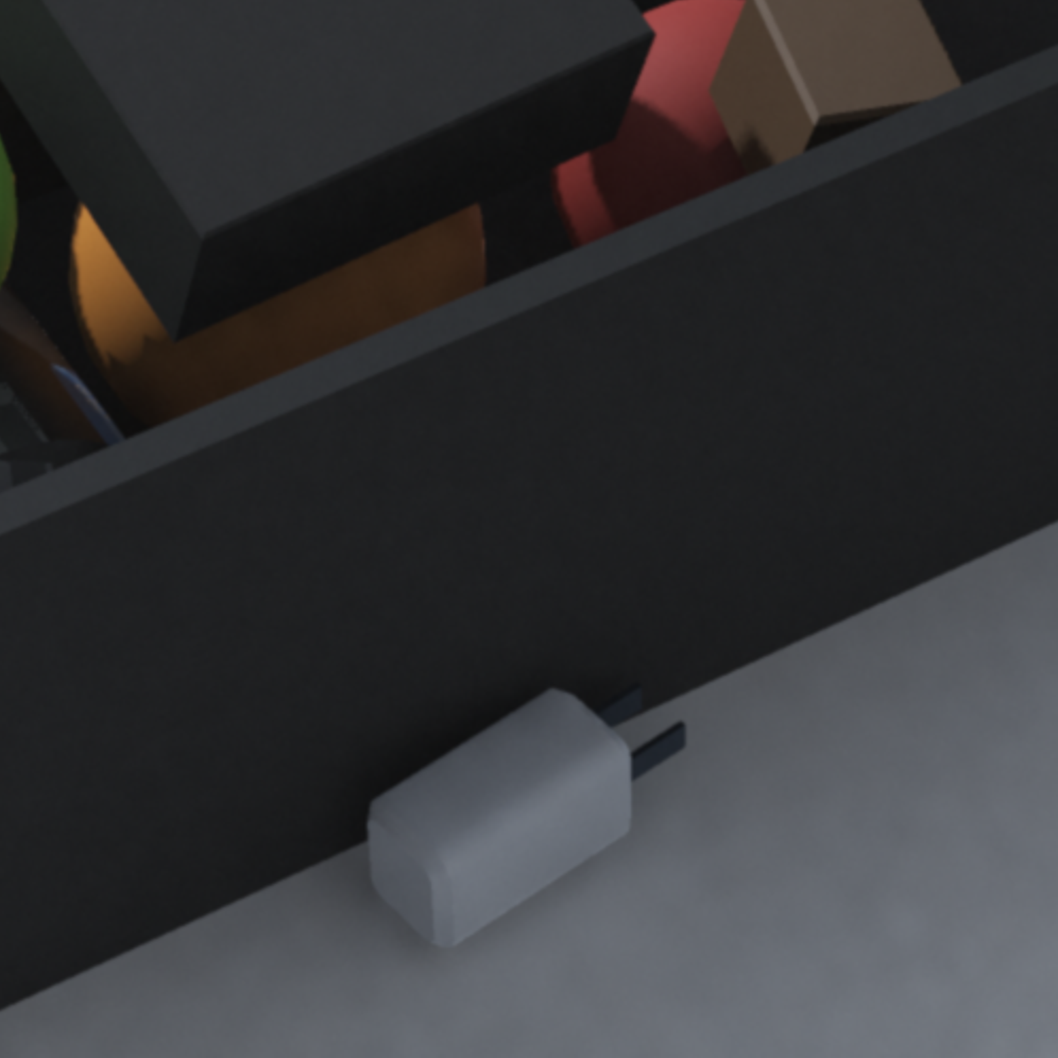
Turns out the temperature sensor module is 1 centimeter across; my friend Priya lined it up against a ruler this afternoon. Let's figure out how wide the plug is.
Around 3 centimeters.

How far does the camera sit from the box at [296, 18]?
Around 94.1 centimeters.

